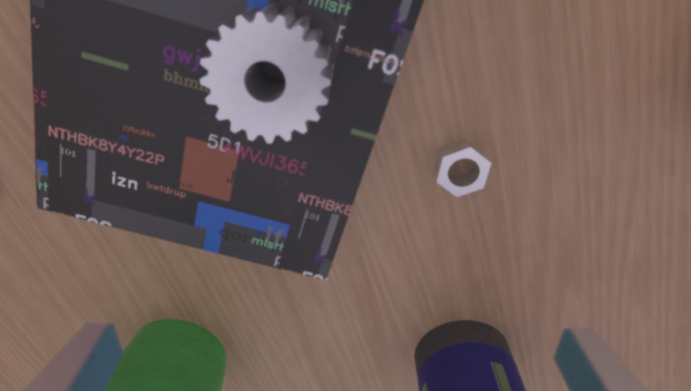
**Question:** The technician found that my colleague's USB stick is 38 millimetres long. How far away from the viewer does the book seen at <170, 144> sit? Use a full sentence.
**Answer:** The book seen at <170, 144> sits 173 millimetres from the camera.

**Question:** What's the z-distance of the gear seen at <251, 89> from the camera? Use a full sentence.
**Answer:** Relative to the camera, the gear seen at <251, 89> sits at a depth of 144 millimetres.

